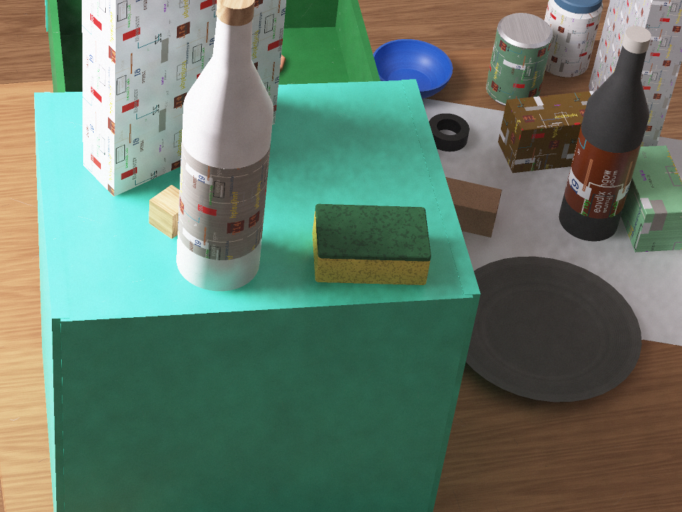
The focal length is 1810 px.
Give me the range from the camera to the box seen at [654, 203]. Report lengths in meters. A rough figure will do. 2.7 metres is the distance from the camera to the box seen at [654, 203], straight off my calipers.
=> 2.7
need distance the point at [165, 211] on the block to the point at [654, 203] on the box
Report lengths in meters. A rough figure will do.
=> 1
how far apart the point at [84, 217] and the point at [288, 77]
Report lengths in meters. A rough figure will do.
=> 0.5
